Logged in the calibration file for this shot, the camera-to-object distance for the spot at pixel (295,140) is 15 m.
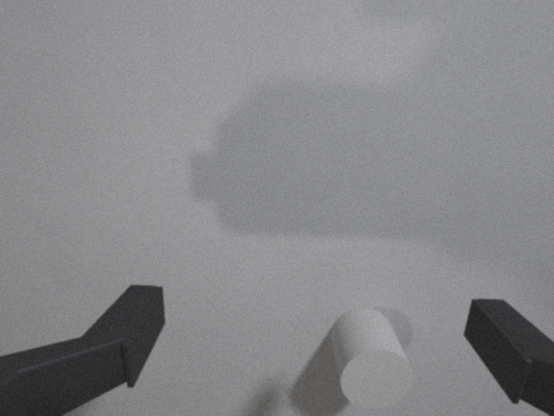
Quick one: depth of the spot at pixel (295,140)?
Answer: About 15.1 cm, going by the photo. Is 15 m a typo?
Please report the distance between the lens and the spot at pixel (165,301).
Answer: 17.4 cm
